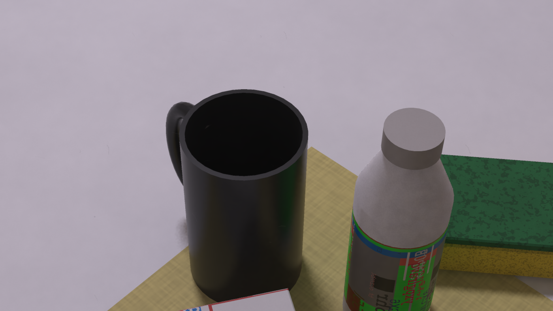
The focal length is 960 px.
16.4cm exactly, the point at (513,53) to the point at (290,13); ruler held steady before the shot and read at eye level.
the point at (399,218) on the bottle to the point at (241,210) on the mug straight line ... 7.9cm
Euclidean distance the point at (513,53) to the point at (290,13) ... 16.4cm
